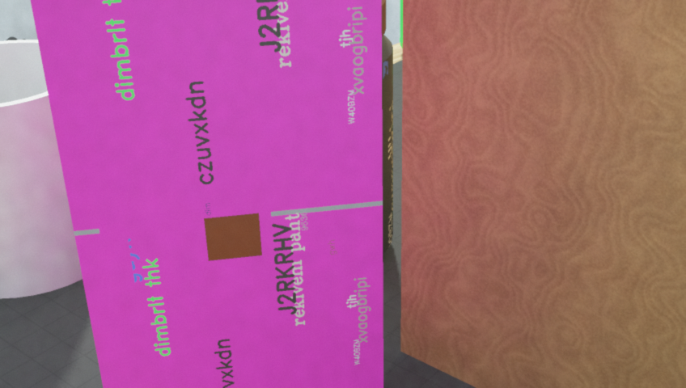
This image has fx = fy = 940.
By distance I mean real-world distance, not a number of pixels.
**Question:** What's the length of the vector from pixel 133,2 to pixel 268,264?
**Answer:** about 64 millimeters

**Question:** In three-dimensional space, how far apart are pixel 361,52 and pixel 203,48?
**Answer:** about 31 millimeters

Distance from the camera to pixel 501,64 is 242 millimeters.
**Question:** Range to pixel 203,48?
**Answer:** about 180 millimeters

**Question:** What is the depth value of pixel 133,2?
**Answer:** about 174 millimeters

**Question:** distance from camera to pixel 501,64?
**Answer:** 242 millimeters

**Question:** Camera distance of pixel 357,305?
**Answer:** about 214 millimeters

